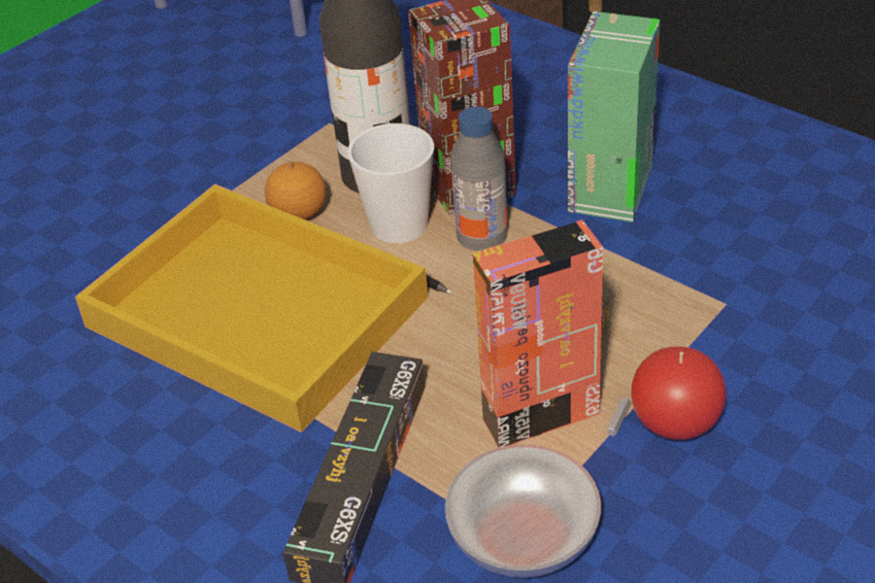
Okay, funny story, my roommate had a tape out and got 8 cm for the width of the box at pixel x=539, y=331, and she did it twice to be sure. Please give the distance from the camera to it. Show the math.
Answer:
Physical size = 8.0 cm (your figure)
Edge pixels: (478, 337), (600, 330)
Size in pixels = √((600 - 478)² + (337 - 330)²) = 122 px
Focal length ≈ 1280 px
Depth = focal length · physical size / size in pixels = 1280 · 8.0 / 122 = 83.9 cm
